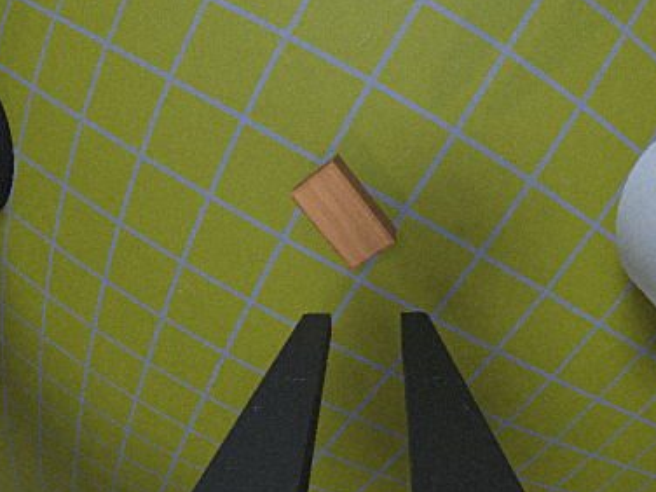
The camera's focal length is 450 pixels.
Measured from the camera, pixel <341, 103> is 165 mm away.
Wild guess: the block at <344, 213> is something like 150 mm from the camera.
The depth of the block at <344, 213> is 164 mm.
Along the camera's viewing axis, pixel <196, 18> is 159 mm out.
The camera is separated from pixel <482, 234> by 177 mm.
